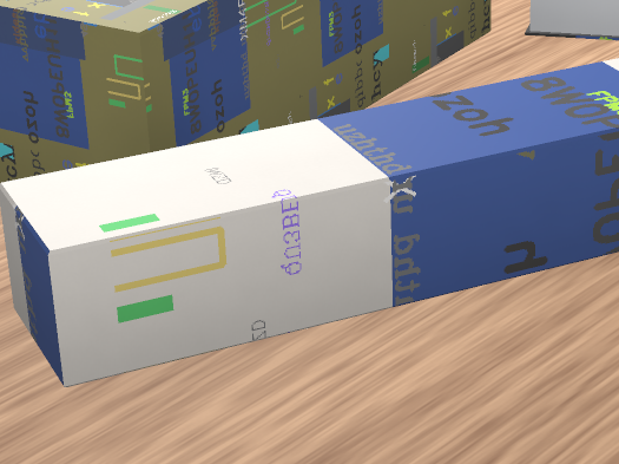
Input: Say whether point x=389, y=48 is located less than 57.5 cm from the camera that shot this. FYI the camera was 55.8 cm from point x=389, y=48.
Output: Yes
